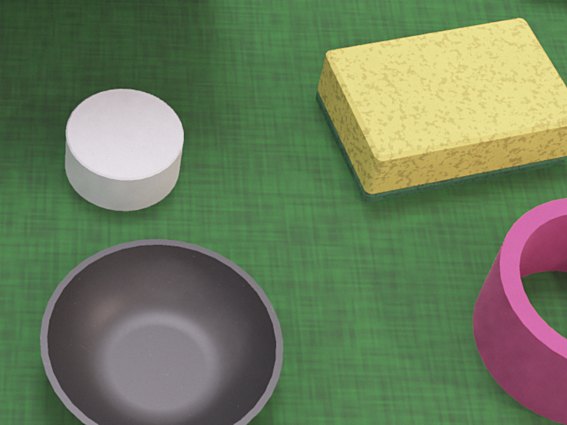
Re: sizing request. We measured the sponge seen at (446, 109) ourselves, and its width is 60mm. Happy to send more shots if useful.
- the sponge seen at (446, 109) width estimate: 60mm
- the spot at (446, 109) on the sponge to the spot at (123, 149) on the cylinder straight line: 122mm
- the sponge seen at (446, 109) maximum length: 90mm
